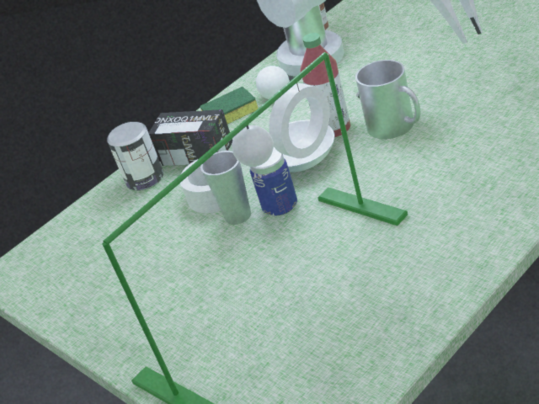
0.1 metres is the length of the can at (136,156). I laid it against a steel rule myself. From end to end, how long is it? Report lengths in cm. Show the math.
Physical span = 10.0 cm, as given
So the length is 10.0 cm.
